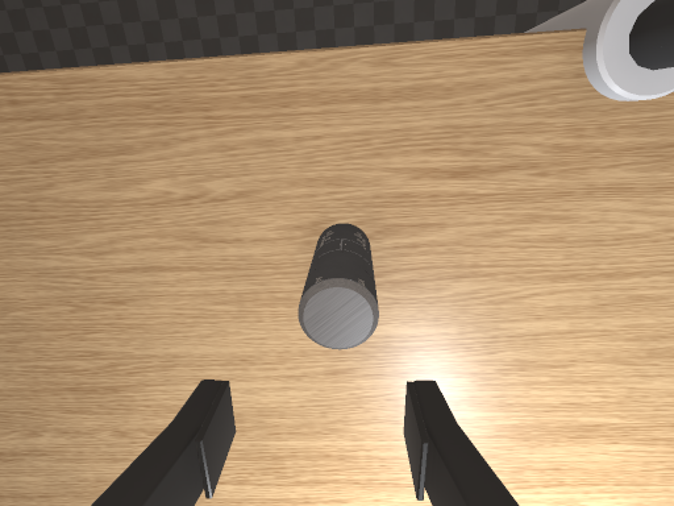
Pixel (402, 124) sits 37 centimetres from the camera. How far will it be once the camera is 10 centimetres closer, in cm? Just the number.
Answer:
27
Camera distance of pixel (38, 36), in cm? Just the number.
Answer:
127.4
